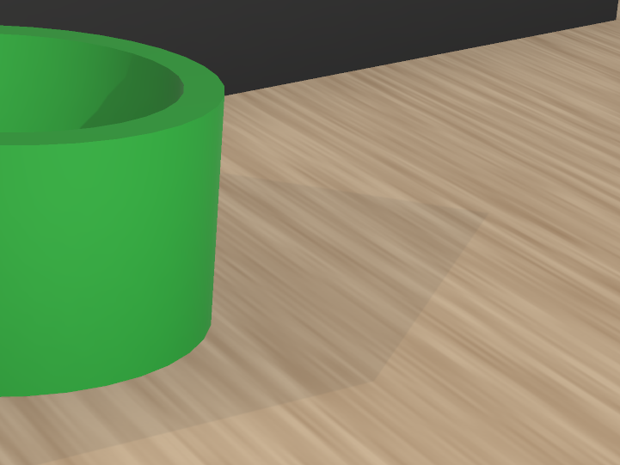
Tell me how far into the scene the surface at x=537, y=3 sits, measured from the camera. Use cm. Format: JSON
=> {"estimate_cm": 67}
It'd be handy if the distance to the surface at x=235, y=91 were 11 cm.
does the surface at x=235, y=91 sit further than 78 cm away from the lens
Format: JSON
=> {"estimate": false}
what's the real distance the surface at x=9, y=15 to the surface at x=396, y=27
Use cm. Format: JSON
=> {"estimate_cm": 16}
